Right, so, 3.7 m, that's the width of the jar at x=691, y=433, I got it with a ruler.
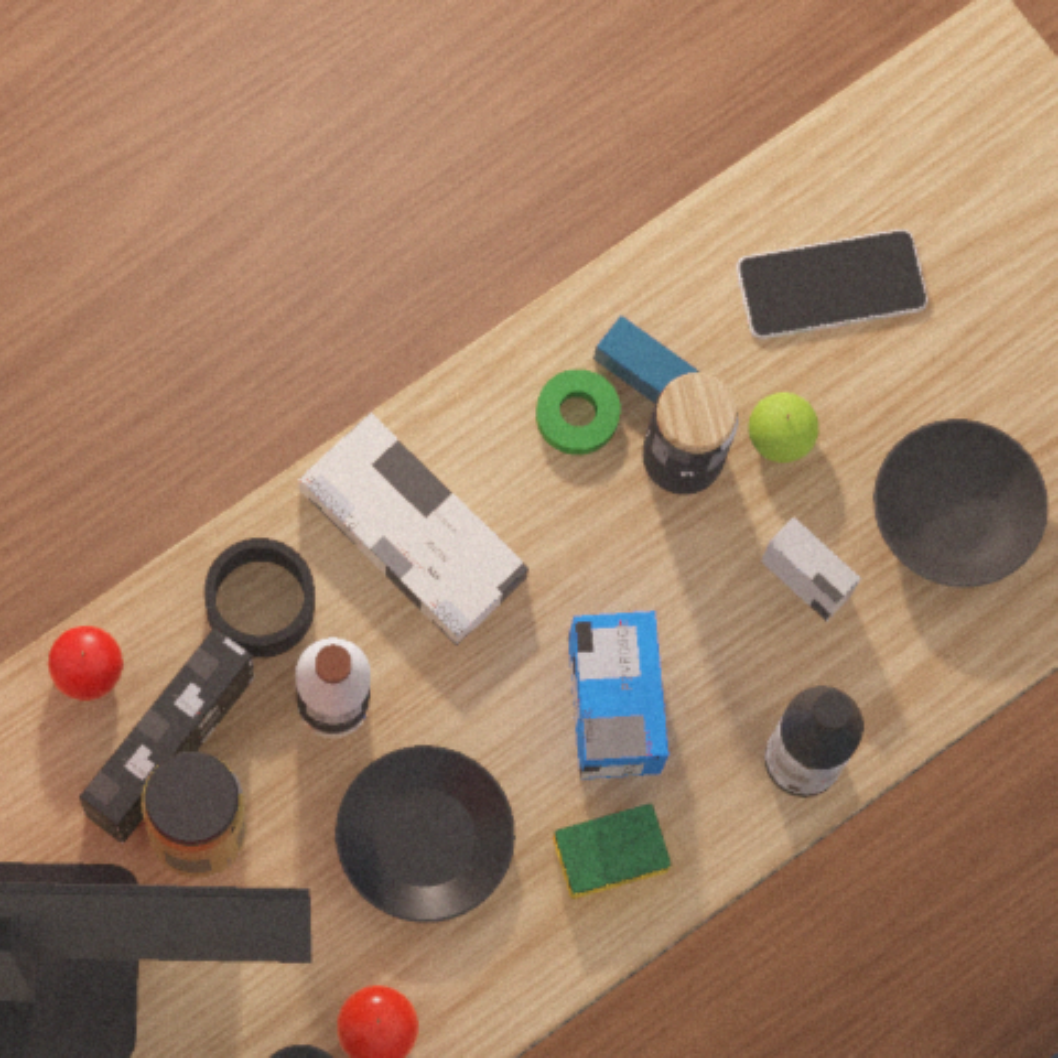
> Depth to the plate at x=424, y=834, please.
3.13 m
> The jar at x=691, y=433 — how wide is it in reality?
Roughly 0.07 m. The 3.7 m figure must have the wrong number or unit.
